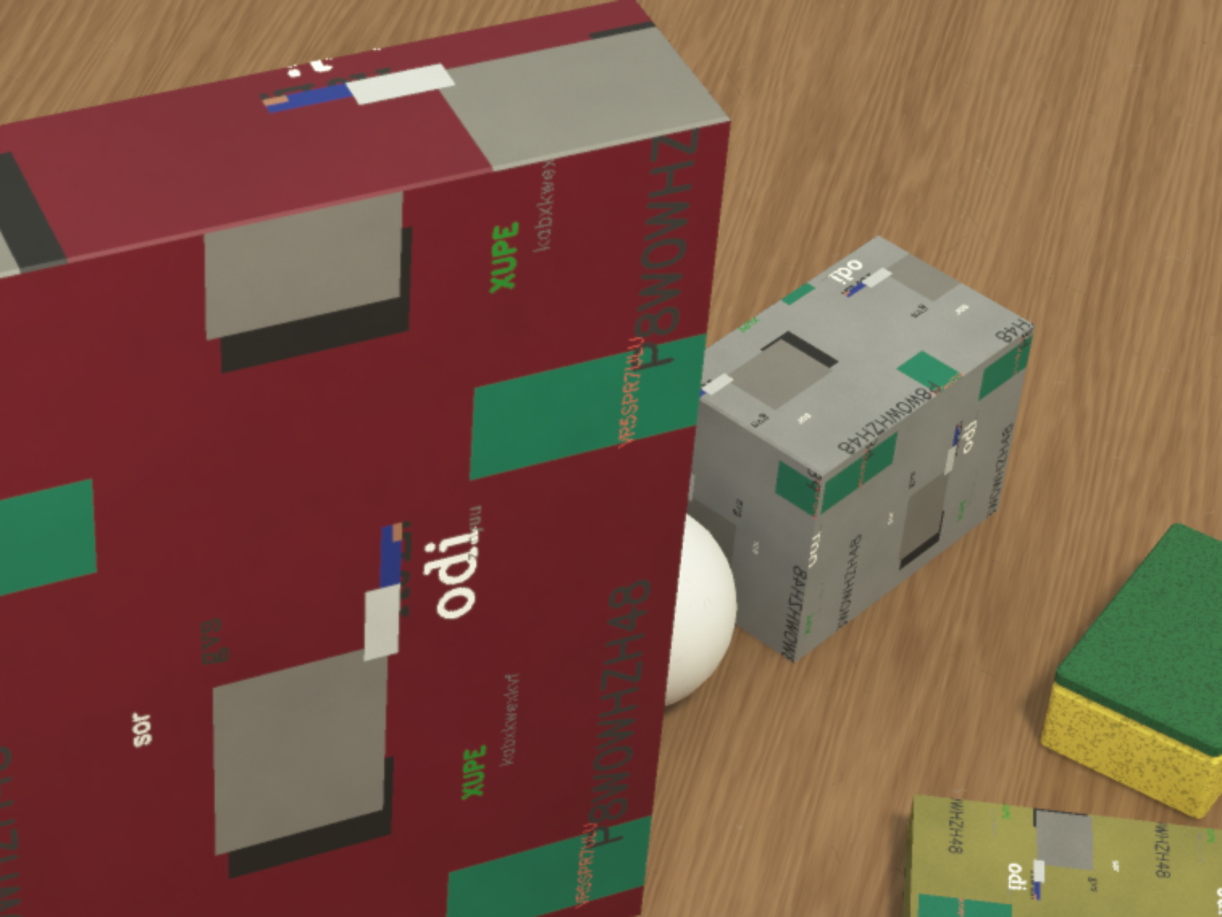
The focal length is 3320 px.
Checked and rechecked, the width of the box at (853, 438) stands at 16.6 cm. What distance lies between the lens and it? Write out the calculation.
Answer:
Actual size ~ 16.6 cm (as stated)
Opposite edges: (712, 534), (1009, 311)
Apparent size = sqrt((1009 - 712)**2 + (534 - 311)**2) = 371 px
Distance from the camera = focal length * actual size / apparent size = 3320 * 16.6 / 371 = 148.5 cm
